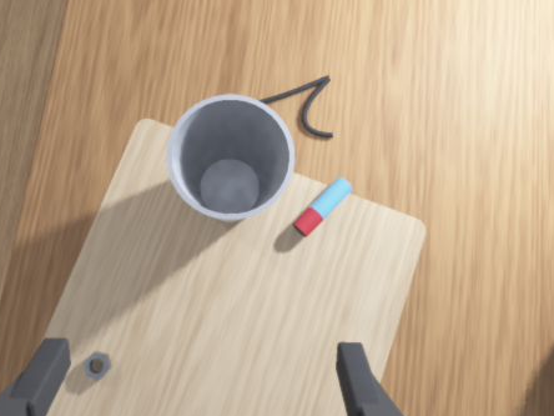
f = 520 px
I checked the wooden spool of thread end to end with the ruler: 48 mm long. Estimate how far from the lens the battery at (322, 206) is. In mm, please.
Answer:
I'd say 381 mm.
